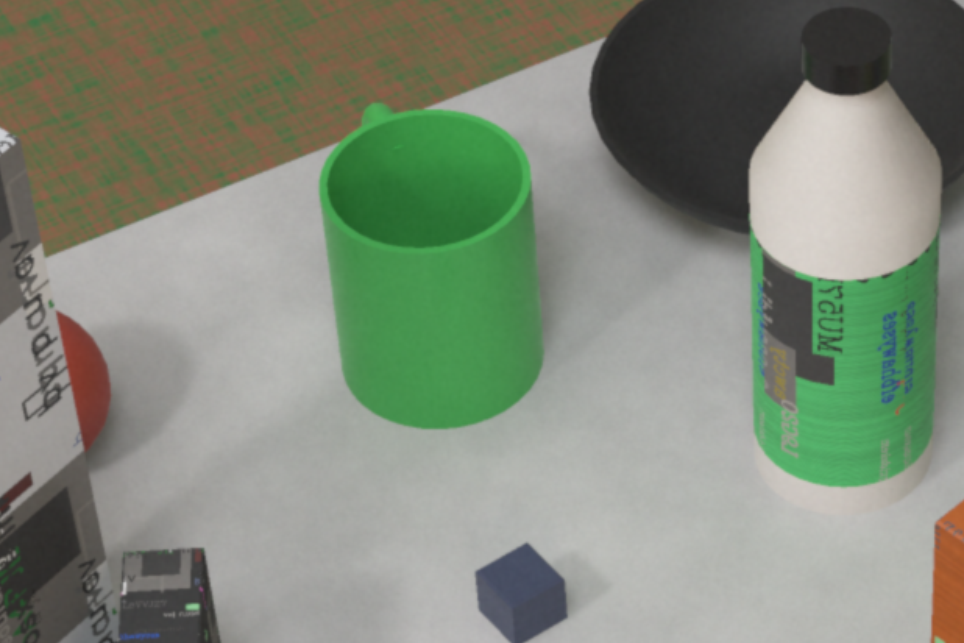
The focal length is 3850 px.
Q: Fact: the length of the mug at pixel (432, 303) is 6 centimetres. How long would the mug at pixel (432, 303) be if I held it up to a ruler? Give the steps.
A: Physical size ~ 6.0 cm, as given
There's nothing to calculate: the length is 6.0 cm.
